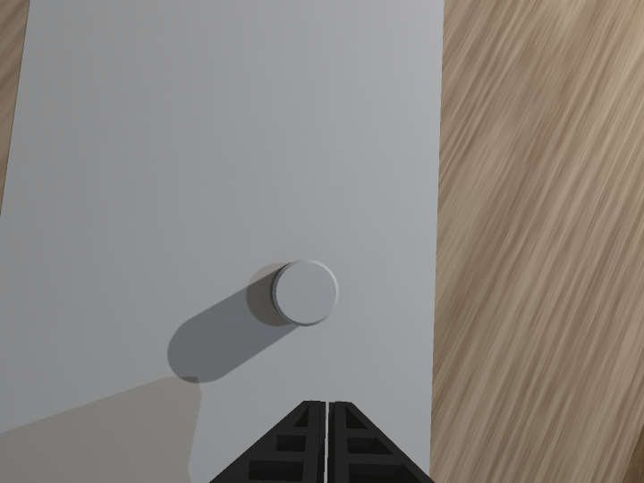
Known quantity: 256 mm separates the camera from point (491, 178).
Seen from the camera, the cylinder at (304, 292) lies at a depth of 201 mm.
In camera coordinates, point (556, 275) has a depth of 258 mm.
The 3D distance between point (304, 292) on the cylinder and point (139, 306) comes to 86 mm.
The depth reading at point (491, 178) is 256 mm.
